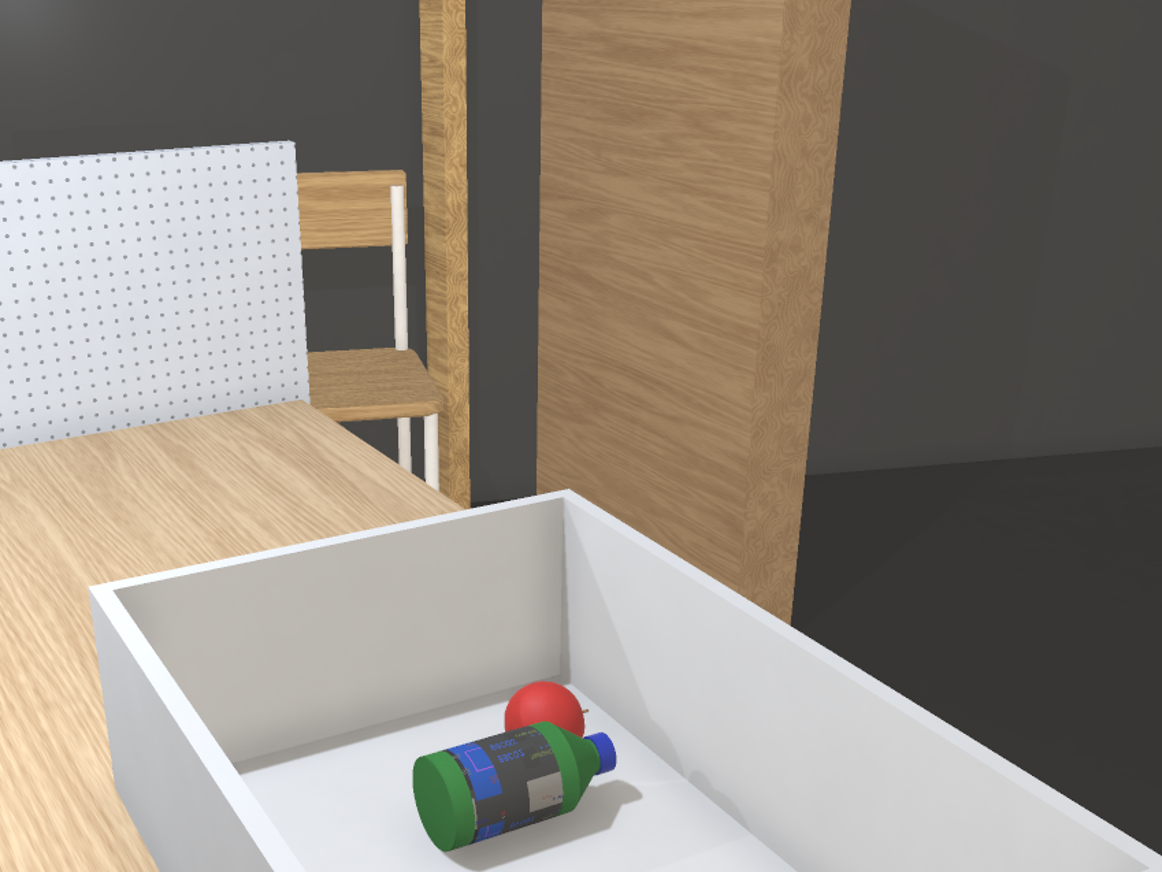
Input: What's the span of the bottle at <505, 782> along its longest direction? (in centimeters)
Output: It's about 15.1 cm long.
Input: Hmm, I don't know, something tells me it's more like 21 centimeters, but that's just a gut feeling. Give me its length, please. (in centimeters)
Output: It's 15.1 cm long.
